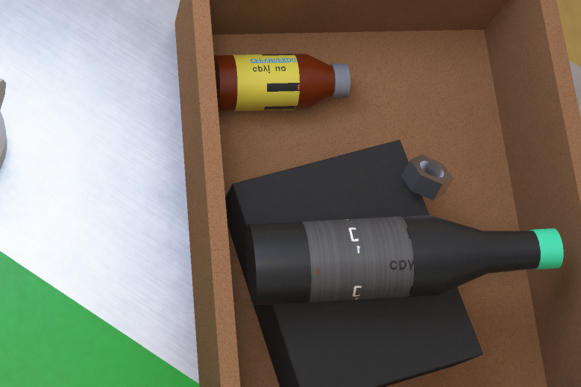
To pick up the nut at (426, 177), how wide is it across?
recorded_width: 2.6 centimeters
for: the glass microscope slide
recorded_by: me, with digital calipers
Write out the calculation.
Depth ≈ 87.6 cm
Endpoints: (406, 166), (447, 188)
Span in the image = √((447 - 406)² + (188 - 166)²) = 47 px
Focal length ≈ 1110 px
True span = depth · span in the image / focal length = 87.6 · 47 / 1110 = 3.7 cm
